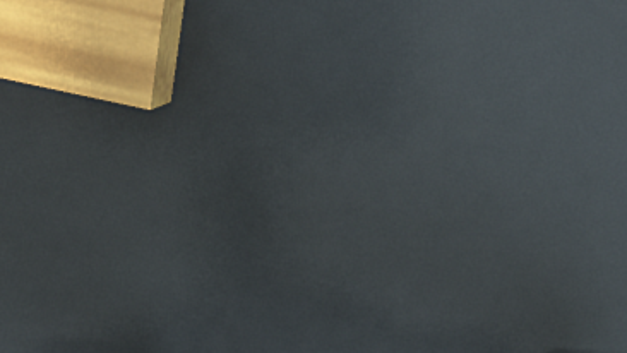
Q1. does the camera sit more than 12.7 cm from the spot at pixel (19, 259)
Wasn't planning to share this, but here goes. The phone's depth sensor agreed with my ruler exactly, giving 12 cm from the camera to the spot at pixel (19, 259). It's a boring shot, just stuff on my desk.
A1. no

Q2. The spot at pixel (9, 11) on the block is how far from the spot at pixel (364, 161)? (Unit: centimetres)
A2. 5.7

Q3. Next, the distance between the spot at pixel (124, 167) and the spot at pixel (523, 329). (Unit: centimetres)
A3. 7.4

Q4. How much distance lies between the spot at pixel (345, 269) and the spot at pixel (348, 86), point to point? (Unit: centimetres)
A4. 3.1

